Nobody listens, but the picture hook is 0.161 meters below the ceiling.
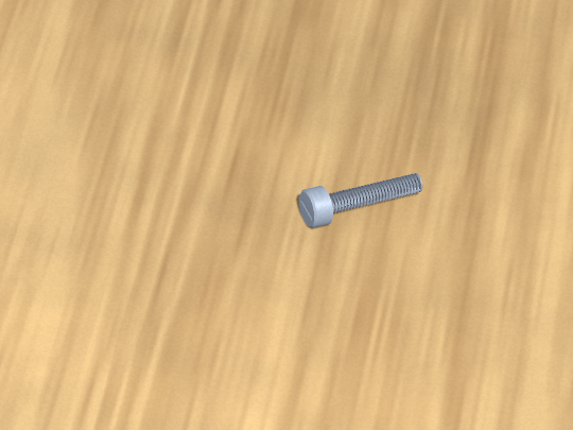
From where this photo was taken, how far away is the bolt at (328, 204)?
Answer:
0.845 meters.
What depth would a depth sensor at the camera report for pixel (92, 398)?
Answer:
0.8 meters.
